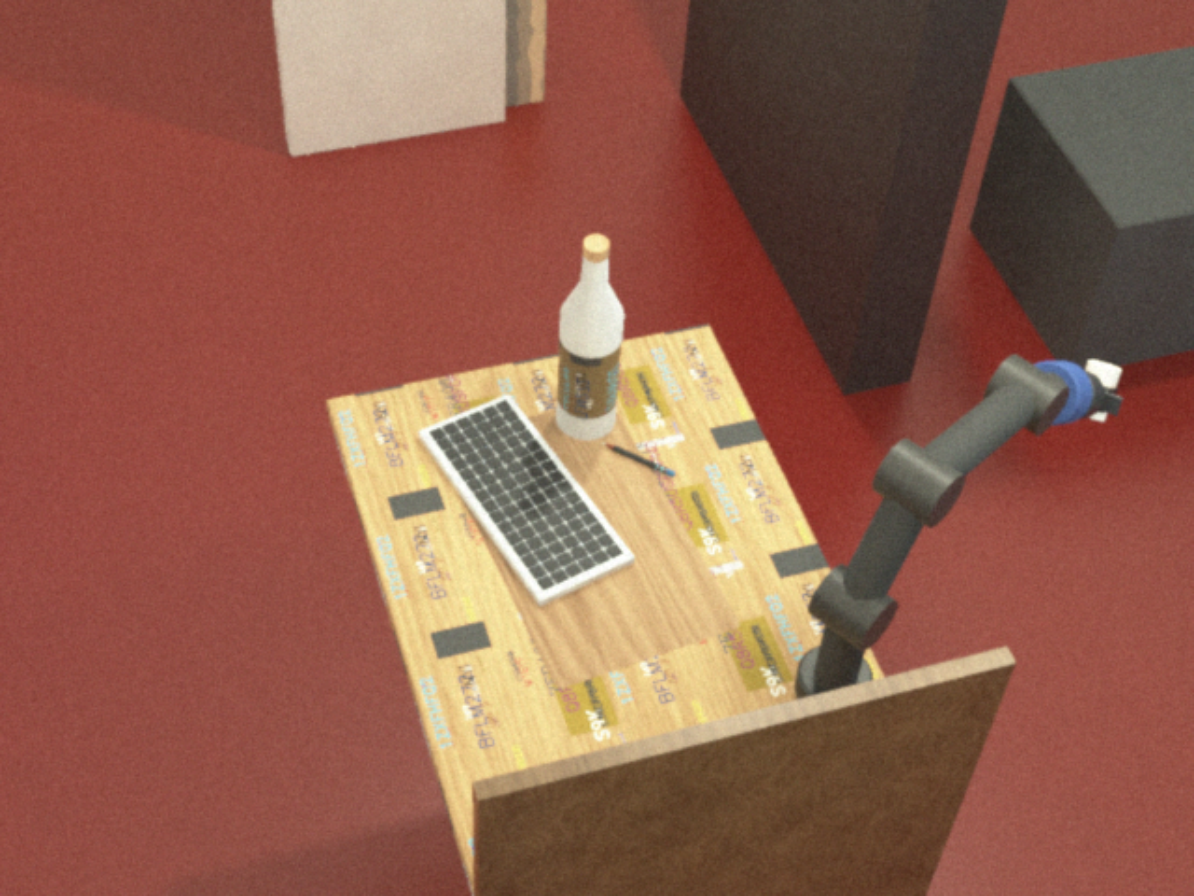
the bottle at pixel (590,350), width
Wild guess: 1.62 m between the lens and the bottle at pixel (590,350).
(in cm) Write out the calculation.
Distance ~ 218.5 cm
Edge pixels: (561, 336), (621, 339)
Span in pixels = sqrt((621 - 561)**2 + (339 - 336)**2) = 60 px
Focal length ~ 1820 px
Real span = distance * span in pixels / focal length = 218.5 * 60 / 1820 = 7.2 cm
